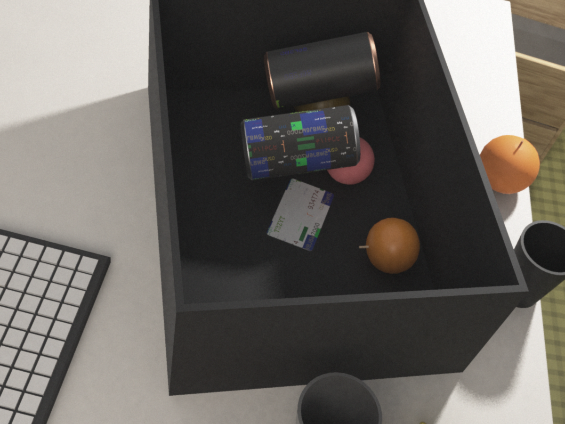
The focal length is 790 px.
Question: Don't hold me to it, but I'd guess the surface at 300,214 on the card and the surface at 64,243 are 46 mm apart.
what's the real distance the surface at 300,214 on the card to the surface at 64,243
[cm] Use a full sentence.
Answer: The direct distance between the surface at 300,214 on the card and the surface at 64,243 works out to 25.9 centimeters.

